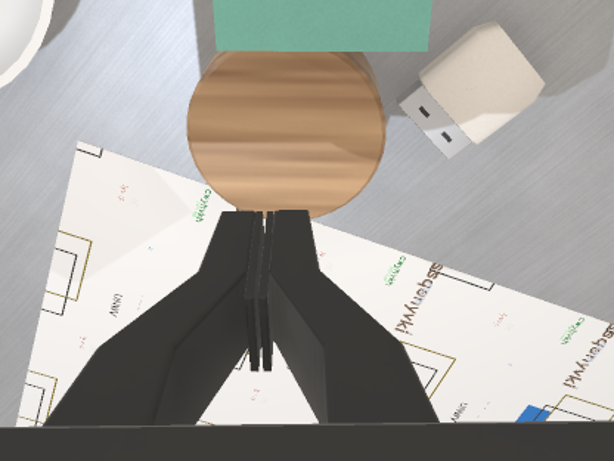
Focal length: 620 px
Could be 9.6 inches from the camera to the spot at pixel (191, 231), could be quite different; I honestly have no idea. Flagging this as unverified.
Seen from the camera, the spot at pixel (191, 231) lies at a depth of 9.4 inches.
